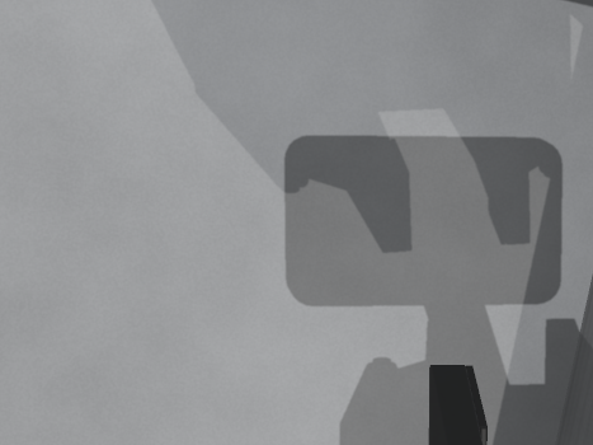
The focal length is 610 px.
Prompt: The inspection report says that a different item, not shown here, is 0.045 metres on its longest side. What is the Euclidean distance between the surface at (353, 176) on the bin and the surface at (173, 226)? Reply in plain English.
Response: From the surface at (353, 176) on the bin to the surface at (173, 226) it is 0.048 metres.

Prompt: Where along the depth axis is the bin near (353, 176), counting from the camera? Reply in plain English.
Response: Along the camera's viewing axis, the bin near (353, 176) is 0.157 metres out.

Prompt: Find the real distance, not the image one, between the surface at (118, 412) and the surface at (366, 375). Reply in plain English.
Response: In the real scene, the surface at (118, 412) and the surface at (366, 375) are separated by 0.064 metres, point to point.

